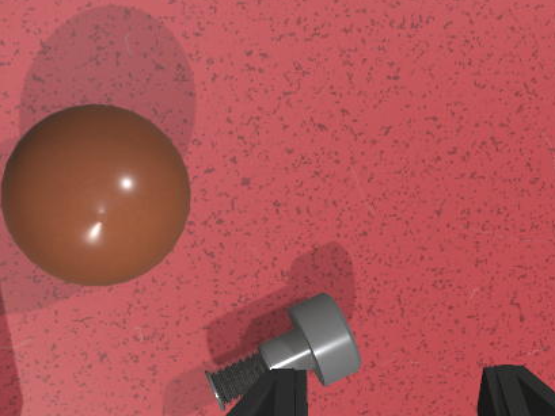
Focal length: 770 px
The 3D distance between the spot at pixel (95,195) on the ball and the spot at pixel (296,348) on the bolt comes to 7 centimetres.
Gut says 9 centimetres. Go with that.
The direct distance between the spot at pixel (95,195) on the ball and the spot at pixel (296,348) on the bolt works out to 7 centimetres.
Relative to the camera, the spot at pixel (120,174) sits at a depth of 15 centimetres.
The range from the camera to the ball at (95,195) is 15 centimetres.
